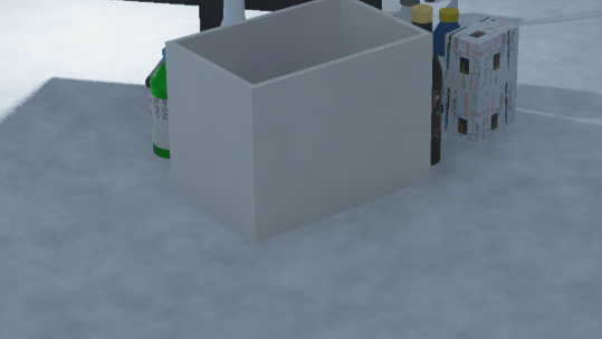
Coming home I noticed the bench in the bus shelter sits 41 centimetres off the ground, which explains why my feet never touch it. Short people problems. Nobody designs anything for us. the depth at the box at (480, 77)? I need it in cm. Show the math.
Actual size ≈ 18.3 cm
Edge pixels: (477, 140), (482, 17)
Size in pixels = √((482 - 477)² + (140 - 17)²) = 123 px
Focal length ≈ 1700 px
Depth = focal length · actual size / size in pixels = 1700 · 18.3 / 123 = 252.9 cm
